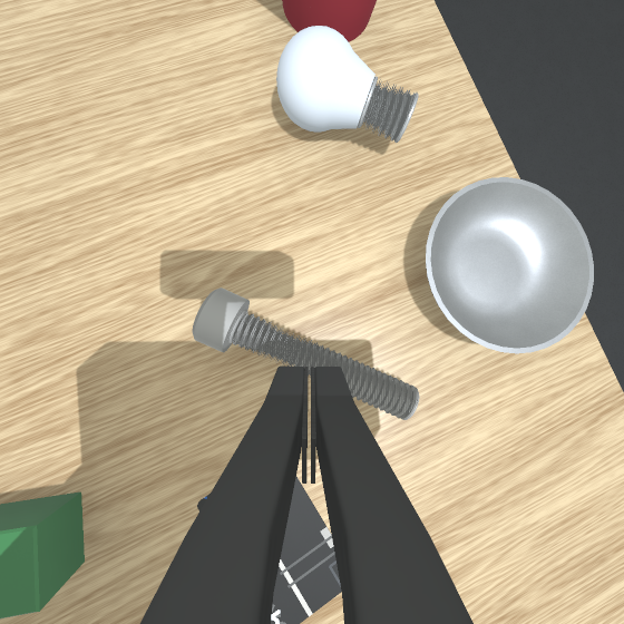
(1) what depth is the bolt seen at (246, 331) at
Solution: 145 mm
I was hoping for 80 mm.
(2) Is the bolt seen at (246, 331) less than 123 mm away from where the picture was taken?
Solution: no
